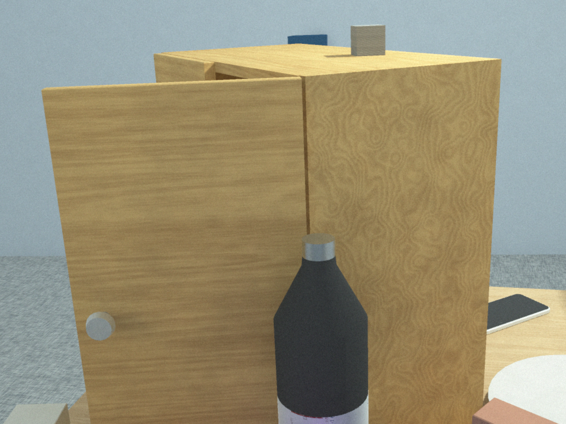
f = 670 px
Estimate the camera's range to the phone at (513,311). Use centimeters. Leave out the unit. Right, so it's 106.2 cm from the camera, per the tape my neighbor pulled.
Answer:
106.2
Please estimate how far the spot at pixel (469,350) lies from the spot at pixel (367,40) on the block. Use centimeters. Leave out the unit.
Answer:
38
